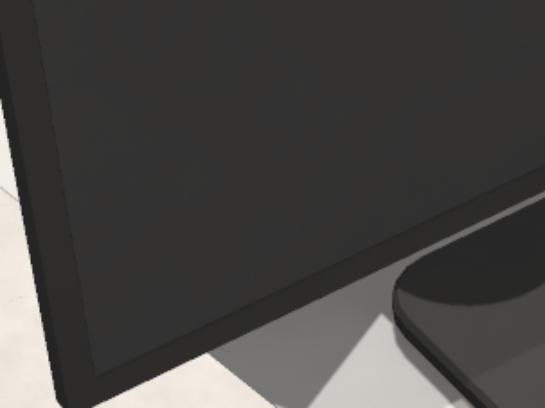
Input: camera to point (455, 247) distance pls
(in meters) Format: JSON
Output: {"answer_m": 0.796}
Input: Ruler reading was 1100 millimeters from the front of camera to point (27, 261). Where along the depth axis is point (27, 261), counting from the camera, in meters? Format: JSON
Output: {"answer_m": 1.1}
